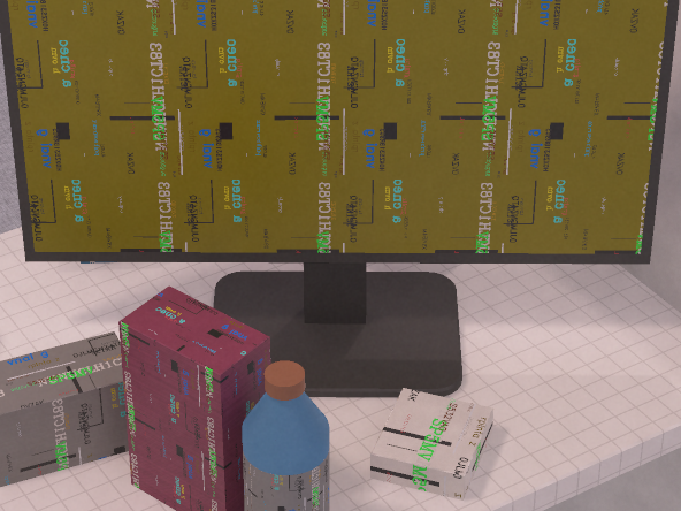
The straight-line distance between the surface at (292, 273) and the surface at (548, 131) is 0.31 meters.
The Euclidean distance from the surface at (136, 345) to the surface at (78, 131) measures 0.22 meters.
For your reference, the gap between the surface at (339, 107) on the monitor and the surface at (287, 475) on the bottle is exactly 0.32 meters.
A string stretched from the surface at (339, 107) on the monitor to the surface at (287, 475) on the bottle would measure 0.32 meters.
